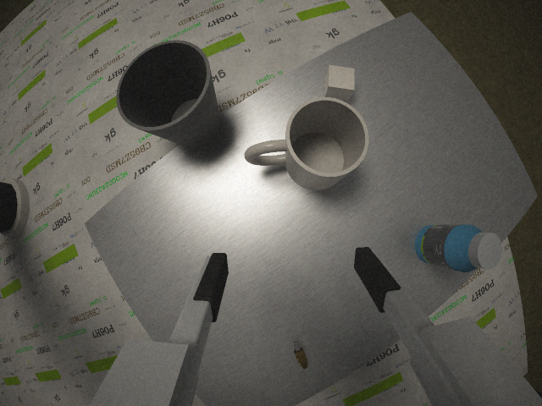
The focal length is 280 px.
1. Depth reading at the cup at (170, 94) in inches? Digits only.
10.6
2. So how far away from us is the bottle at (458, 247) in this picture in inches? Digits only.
7.7
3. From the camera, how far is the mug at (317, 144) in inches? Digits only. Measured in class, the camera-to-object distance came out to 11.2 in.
11.2
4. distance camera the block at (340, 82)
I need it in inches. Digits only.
10.4
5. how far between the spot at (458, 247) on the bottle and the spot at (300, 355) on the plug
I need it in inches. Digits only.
7.5
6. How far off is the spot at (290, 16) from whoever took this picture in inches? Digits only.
12
